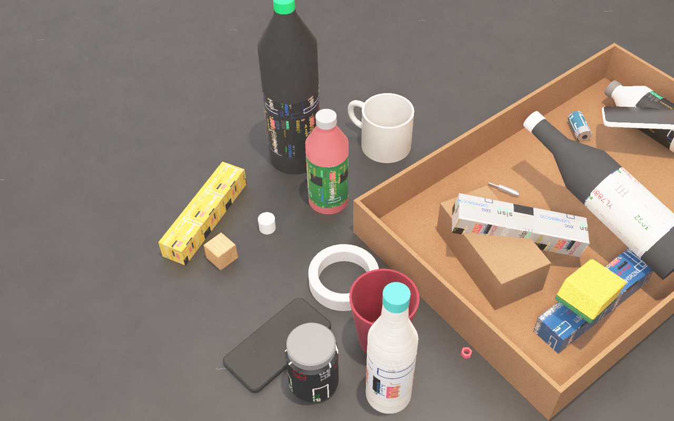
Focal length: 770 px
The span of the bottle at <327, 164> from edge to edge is 62 mm.
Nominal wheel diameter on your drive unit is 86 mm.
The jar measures 64 mm across.
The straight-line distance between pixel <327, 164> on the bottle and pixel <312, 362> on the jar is 321 mm.
